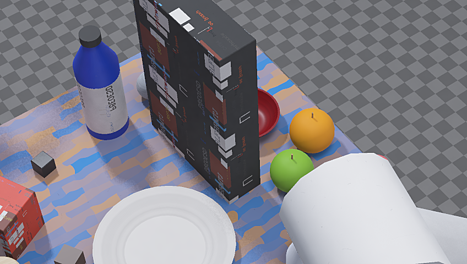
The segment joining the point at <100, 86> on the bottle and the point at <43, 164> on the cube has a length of 15cm.
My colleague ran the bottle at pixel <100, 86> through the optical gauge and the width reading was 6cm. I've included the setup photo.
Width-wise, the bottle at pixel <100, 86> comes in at 6cm.
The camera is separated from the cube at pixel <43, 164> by 149cm.
